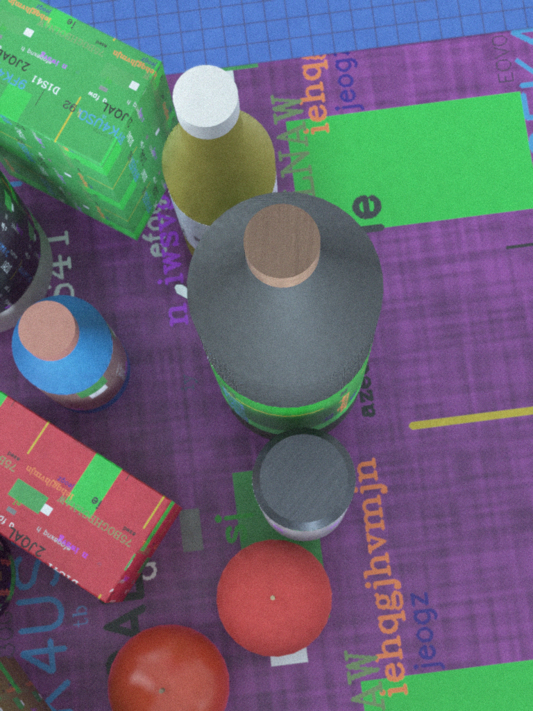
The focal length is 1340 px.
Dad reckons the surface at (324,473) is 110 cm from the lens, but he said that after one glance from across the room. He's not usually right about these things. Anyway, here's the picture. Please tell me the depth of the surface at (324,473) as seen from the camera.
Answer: 68.4 cm.
